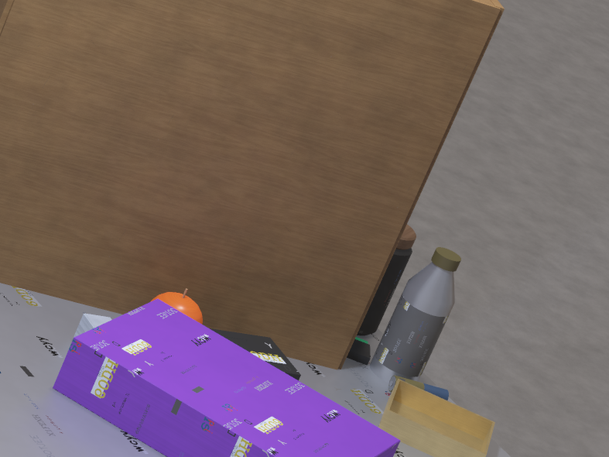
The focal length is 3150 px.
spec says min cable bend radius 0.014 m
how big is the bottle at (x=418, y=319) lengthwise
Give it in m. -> 0.15 m
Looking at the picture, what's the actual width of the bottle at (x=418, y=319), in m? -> 0.06 m
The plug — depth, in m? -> 3.46 m
